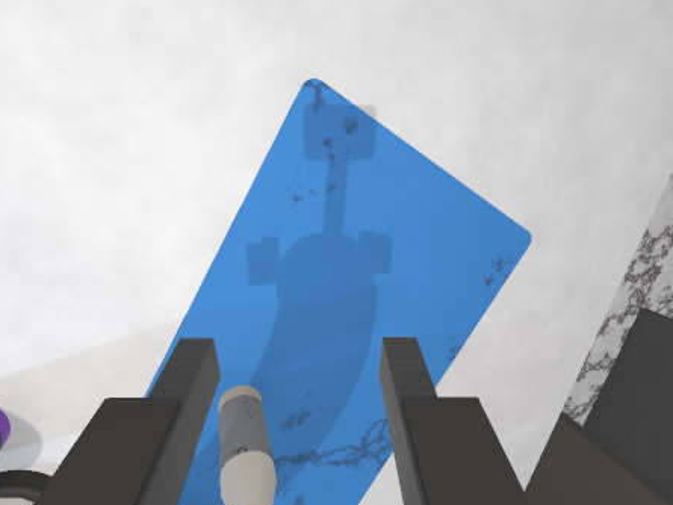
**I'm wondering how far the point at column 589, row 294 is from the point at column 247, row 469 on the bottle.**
About 487 mm.

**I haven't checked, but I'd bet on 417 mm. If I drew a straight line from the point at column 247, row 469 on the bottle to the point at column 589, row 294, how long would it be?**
About 487 mm.

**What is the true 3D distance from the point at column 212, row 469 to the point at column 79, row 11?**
About 432 mm.

